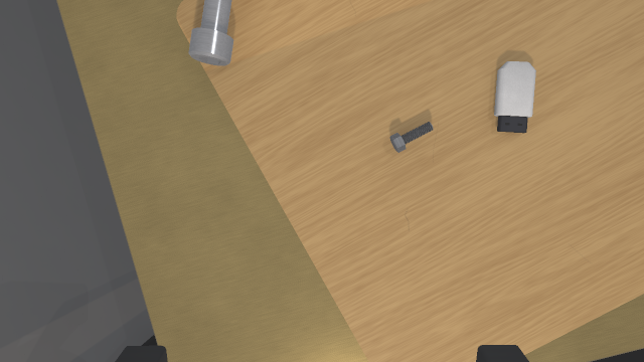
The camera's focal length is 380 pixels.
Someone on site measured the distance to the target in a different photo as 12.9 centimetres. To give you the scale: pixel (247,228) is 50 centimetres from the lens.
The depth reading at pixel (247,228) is 50 centimetres.
